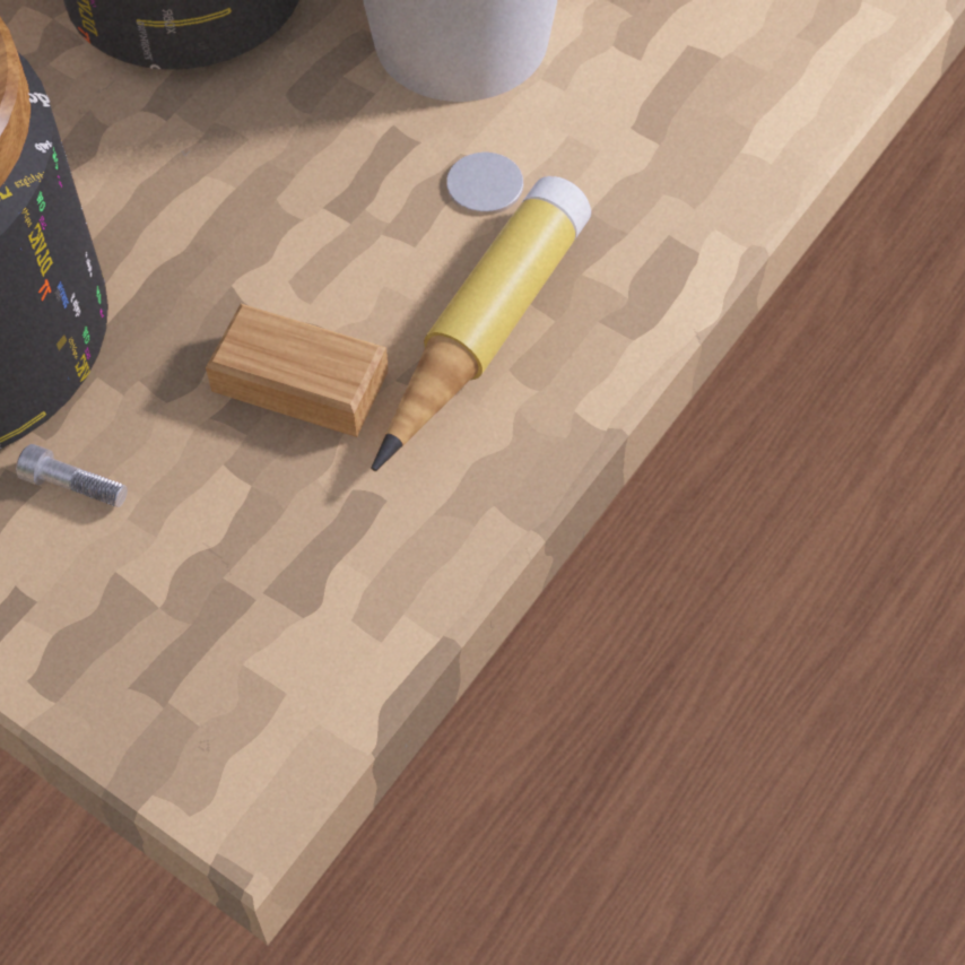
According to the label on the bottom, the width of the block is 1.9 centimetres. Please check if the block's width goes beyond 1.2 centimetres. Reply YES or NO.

YES

